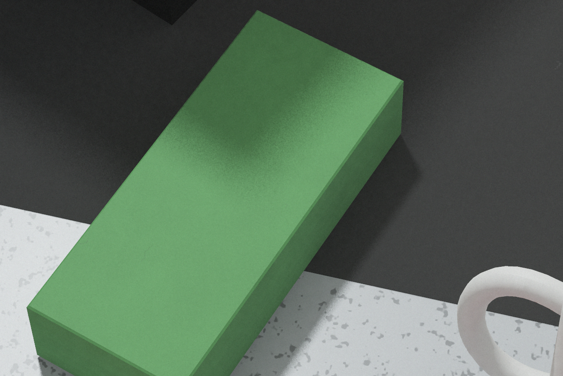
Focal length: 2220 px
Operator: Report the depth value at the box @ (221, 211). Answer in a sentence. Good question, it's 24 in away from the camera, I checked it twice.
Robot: The distance from the camera to the box @ (221, 211) is 24 in.
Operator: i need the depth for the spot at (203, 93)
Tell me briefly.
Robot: The spot at (203, 93) is at a depth of 24.9 in.
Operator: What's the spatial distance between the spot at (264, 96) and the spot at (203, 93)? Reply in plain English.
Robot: Straight-line distance, the spot at (264, 96) to the spot at (203, 93): 0.7 in.
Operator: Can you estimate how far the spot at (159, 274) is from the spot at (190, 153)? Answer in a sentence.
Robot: The vector from the spot at (190, 153) to the spot at (159, 274) has a length of 1.6 in.
